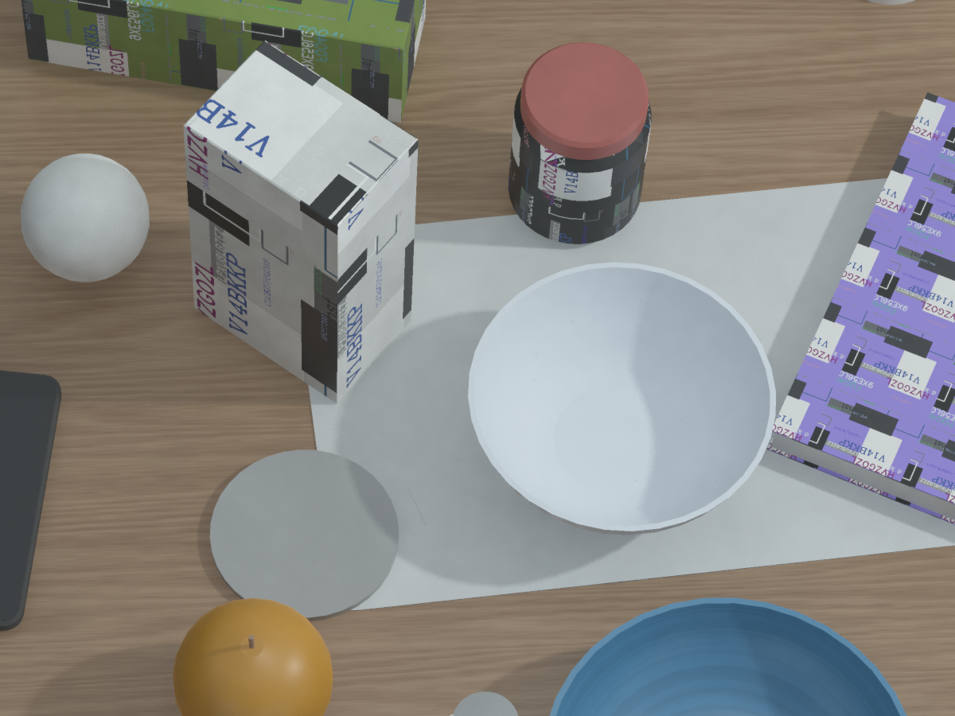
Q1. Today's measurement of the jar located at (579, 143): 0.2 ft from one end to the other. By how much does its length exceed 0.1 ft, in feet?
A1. Going by the figure you gave, it's 0.1 ft.

